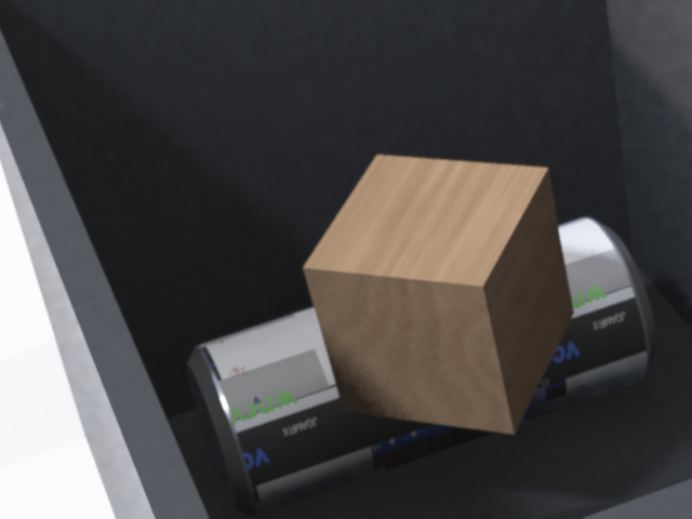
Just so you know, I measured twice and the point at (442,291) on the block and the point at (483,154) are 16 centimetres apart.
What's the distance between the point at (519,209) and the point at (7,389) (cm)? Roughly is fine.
about 28 centimetres
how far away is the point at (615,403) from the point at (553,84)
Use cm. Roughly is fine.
about 12 centimetres
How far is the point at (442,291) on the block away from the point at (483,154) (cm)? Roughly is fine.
16 centimetres
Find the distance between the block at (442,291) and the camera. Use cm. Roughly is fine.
about 63 centimetres
